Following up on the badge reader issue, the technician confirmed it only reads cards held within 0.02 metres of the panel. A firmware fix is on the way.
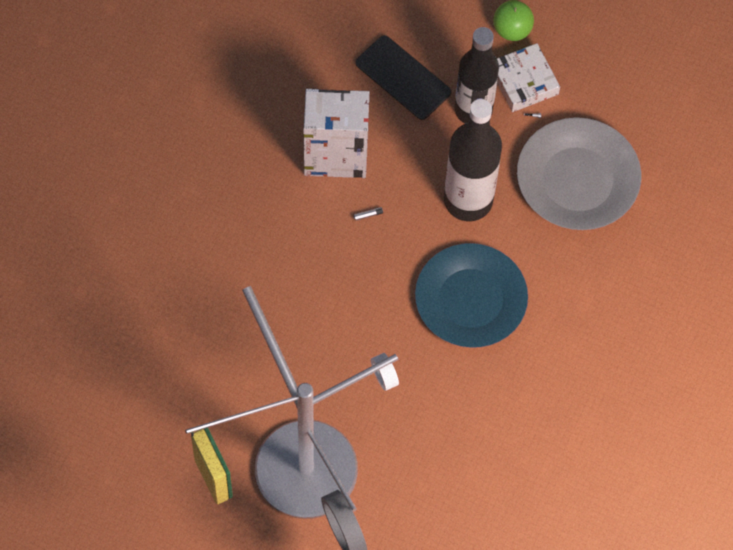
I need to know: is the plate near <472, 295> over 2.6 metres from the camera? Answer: Yep.
